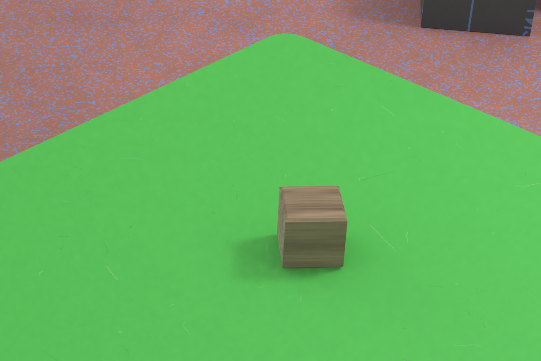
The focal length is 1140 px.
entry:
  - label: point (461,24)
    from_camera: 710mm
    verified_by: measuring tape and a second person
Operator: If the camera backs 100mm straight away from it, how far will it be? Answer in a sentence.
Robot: That would be 810mm.
